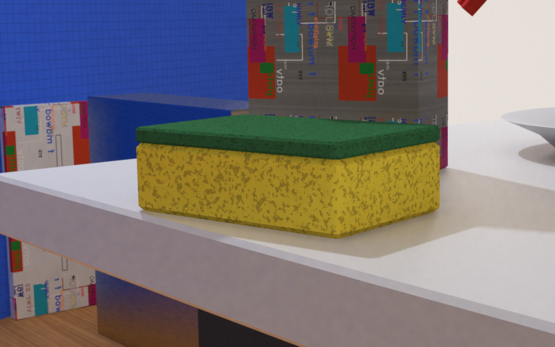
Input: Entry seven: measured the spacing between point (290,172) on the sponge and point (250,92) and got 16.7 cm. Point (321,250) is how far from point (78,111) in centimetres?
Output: 336 cm.
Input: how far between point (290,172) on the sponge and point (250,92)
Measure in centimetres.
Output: 16.7 cm.
